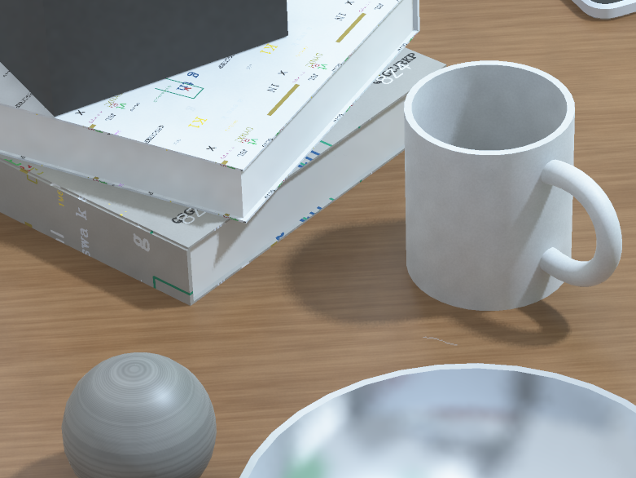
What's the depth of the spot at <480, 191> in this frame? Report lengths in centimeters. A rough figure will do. 115
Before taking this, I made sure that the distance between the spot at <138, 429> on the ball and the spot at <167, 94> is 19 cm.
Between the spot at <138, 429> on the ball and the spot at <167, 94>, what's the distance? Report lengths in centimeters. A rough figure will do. 19
